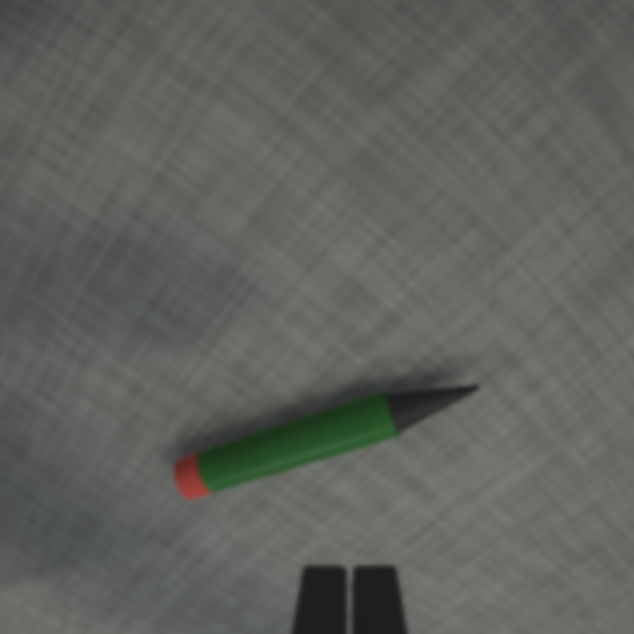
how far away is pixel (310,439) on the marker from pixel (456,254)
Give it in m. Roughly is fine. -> 0.08
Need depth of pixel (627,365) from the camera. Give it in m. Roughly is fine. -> 0.19
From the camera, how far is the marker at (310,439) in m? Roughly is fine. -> 0.19
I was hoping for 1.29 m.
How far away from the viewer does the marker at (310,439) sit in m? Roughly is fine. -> 0.19
